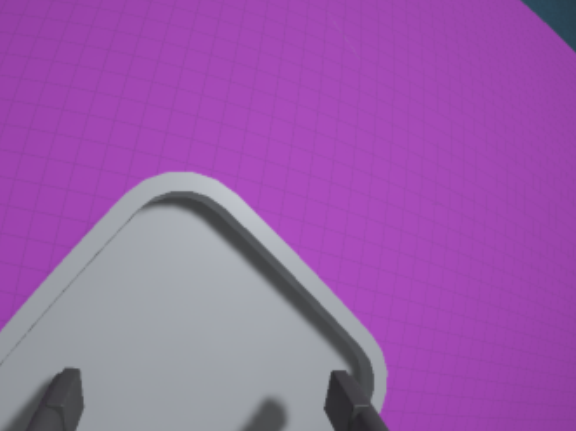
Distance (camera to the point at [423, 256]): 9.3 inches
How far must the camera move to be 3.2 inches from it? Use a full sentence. It works out to 6.1 inches.
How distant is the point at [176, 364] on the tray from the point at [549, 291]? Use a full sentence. Measured point to point, the point at [176, 364] on the tray and the point at [549, 291] are 11.1 inches apart.
